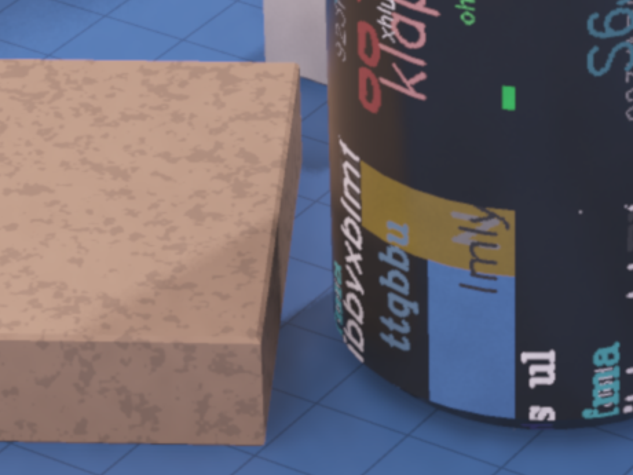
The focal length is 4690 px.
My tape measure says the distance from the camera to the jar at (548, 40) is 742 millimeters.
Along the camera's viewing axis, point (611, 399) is 779 millimeters out.
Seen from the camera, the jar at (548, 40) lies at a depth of 742 millimeters.
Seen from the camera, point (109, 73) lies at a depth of 851 millimeters.
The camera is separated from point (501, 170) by 756 millimeters.
